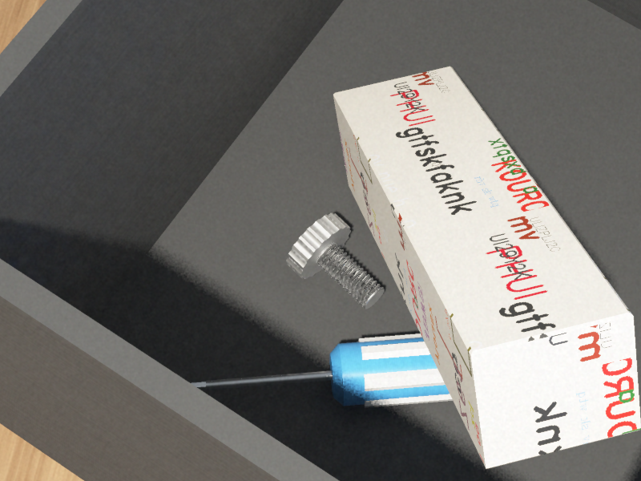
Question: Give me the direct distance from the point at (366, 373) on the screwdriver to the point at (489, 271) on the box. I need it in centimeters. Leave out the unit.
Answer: 9.8

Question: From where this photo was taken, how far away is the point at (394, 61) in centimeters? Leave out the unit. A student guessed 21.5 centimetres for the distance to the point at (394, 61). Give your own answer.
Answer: 58.3

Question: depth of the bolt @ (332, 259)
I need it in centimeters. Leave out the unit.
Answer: 53.3

